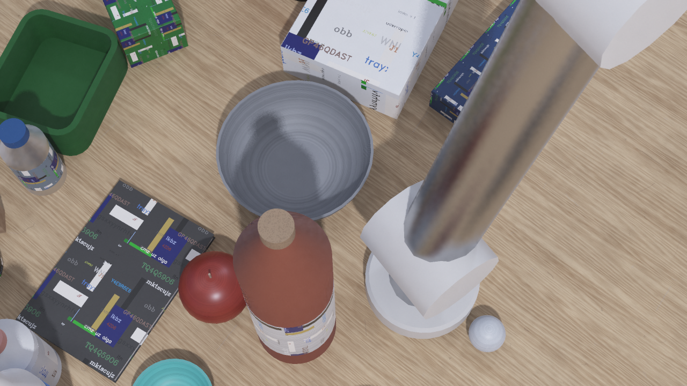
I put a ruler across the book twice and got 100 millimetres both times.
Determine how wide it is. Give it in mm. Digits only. 100
